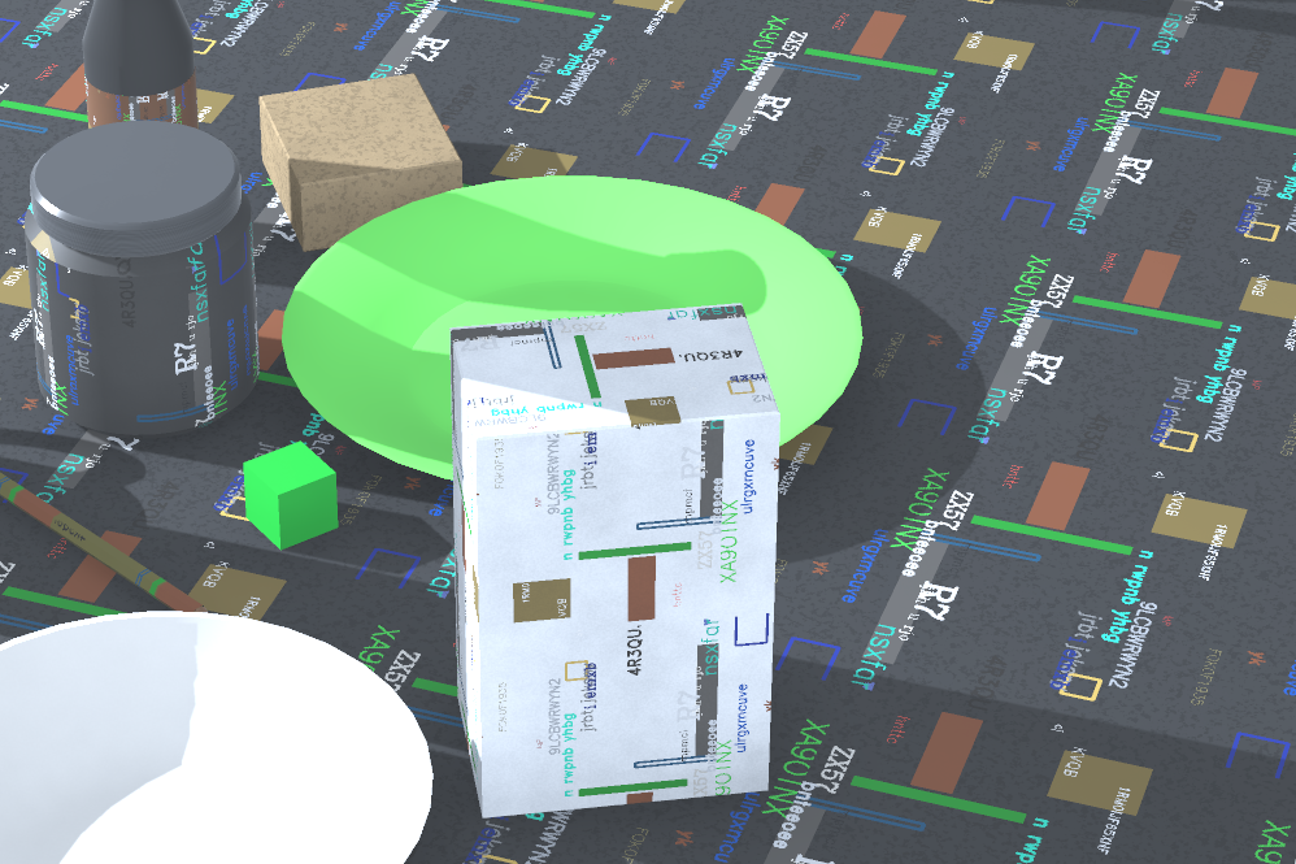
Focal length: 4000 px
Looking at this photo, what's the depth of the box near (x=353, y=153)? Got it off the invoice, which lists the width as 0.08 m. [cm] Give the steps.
Physical size: about 8.0 cm (given)
Opposite edges: (273, 182), (433, 109)
Size in the image = sqrt((433 - 273)^2 + (182 - 109)^2) = 176 px
Depth = focal length * physical size / size in the image = 4000 * 8.0 / 176 = 181.8 cm
